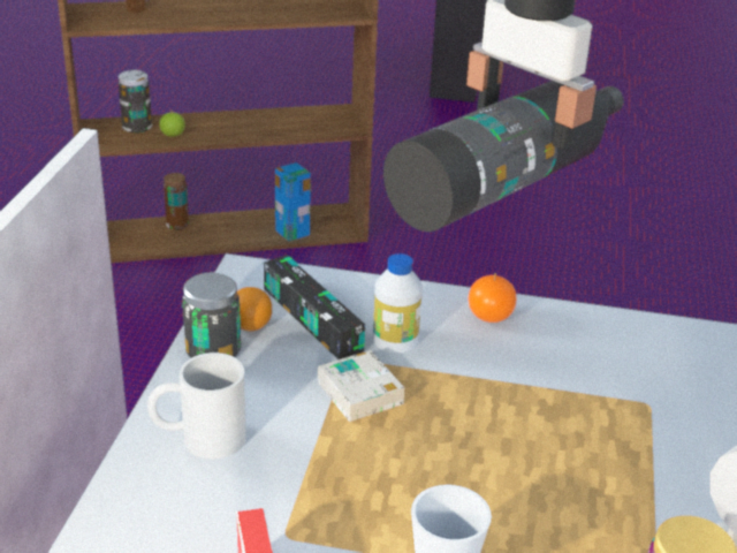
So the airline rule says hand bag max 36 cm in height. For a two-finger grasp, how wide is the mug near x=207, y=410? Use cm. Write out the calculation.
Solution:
Distance ≈ 119.4 cm
Opposite edges: (147, 408), (244, 405)
Size in the image = sqrt((244 - 147)^2 + (408 - 405)^2) = 97 px
Focal length ≈ 1100 px
Physical size = distance * size in the image / focal length = 119.4 * 97 / 1100 = 10.5 cm
